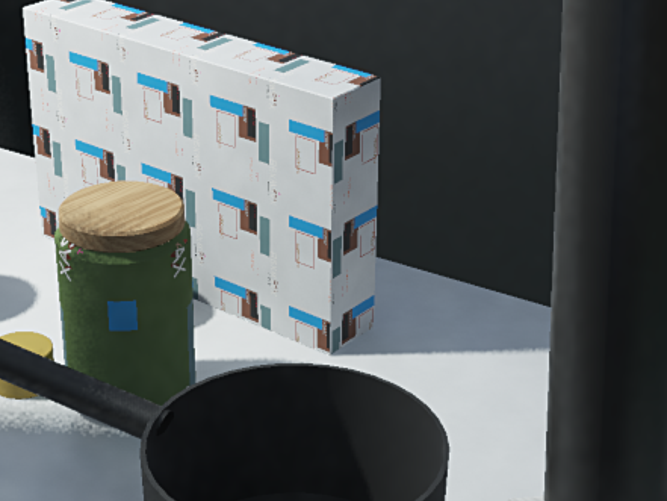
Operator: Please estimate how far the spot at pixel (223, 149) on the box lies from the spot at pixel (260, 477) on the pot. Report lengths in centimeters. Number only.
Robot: 26.8
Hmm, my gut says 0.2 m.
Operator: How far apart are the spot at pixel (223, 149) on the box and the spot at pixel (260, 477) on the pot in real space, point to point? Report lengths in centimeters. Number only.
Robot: 26.8
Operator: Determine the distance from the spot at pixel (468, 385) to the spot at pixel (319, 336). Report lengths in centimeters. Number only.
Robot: 11.4
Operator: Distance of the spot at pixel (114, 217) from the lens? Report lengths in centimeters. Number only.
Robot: 97.2
